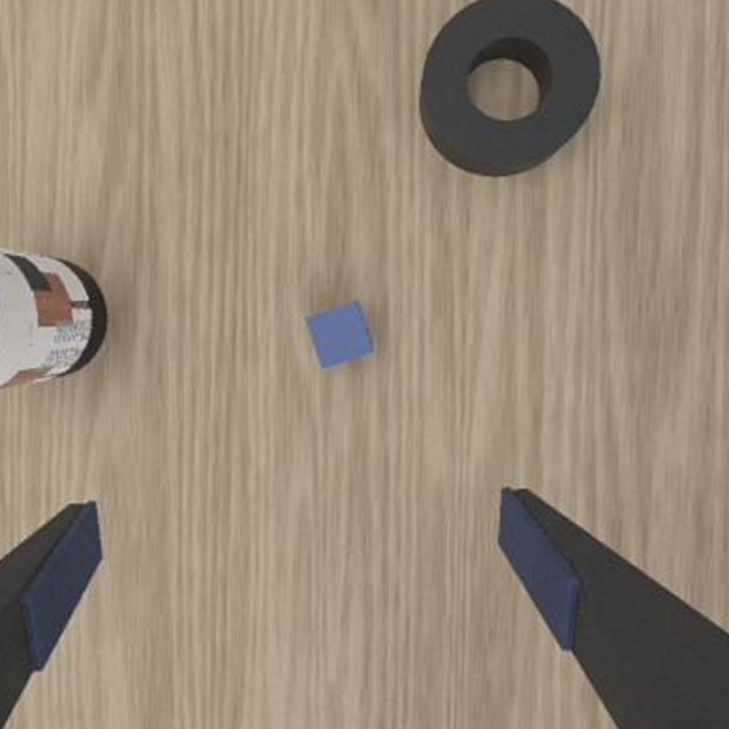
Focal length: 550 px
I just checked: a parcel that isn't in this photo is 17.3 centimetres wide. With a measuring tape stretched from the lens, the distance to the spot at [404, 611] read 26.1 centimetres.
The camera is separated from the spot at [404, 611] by 26.1 centimetres.
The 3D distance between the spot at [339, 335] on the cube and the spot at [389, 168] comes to 8 centimetres.
